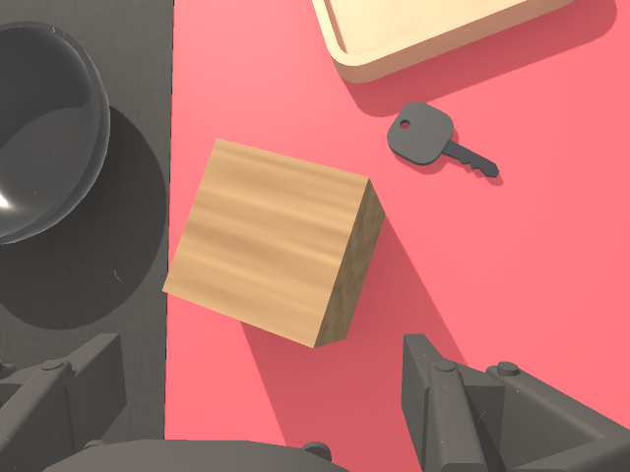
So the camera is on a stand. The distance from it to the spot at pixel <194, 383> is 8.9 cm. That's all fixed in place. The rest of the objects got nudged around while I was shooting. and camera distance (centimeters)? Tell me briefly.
8.9 cm, as you mentioned.

